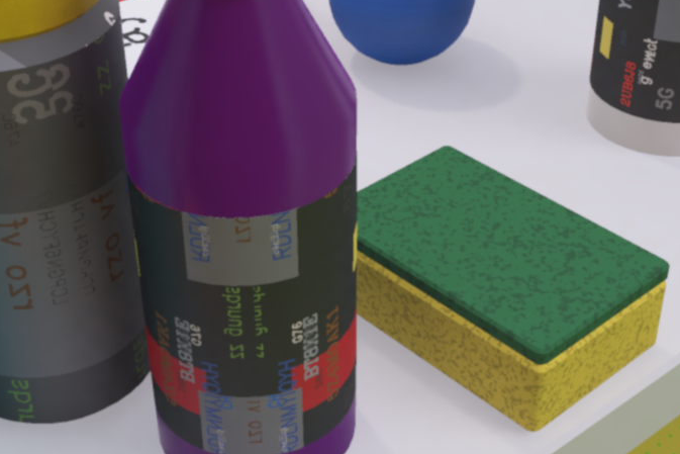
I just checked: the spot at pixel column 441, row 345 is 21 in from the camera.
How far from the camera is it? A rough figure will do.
21 in.

